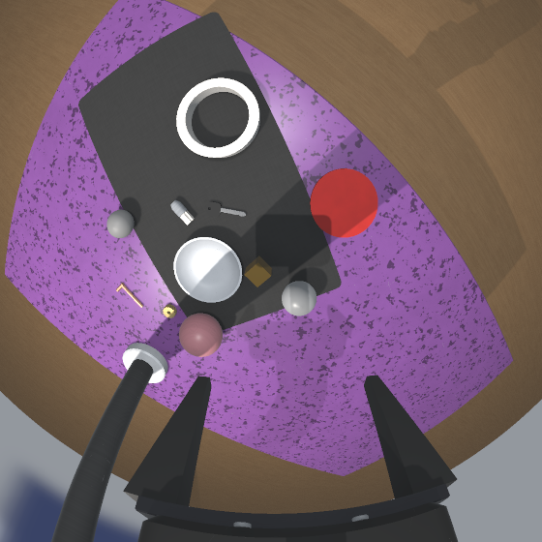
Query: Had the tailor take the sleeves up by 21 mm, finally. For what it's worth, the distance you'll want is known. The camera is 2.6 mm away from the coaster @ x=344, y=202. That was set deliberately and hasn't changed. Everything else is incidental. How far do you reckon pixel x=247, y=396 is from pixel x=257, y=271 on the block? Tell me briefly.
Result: Roughly 281 mm in a straight line.
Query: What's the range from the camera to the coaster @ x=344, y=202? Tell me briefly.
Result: That 2.6 mm doesn't fit this picture. I'd estimate 317 mm.
